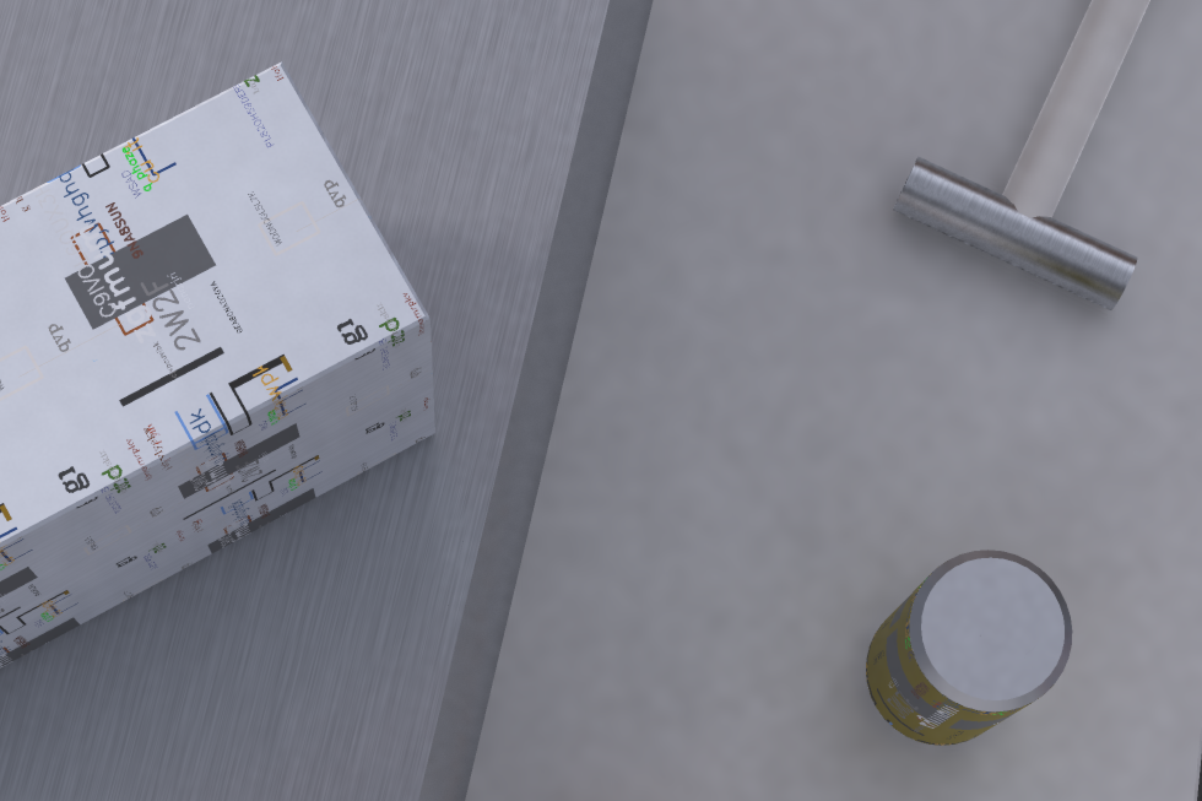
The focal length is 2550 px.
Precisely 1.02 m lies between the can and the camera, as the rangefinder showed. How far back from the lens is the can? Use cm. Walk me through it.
Depth ≈ 102.0 cm (as stated)
Answer: 102.0 cm
